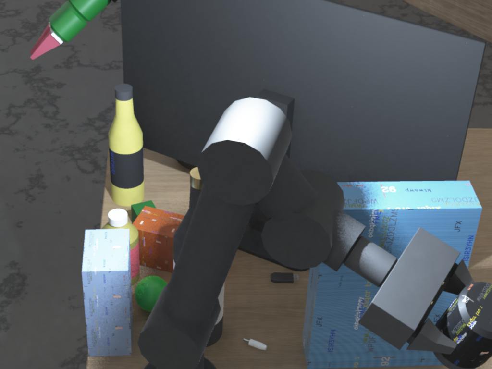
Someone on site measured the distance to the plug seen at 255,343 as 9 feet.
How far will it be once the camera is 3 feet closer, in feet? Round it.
6 feet
